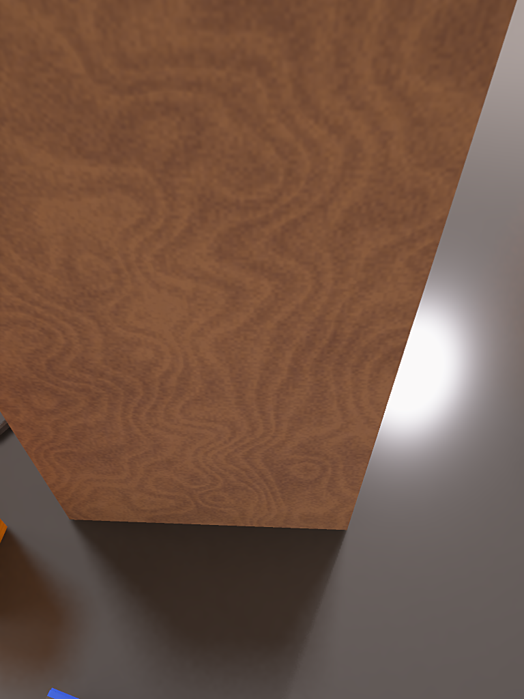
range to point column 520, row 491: 0.335m.
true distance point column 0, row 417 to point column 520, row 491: 0.358m.
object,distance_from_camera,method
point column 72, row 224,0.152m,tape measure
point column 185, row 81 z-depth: 0.121m.
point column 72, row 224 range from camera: 0.152m.
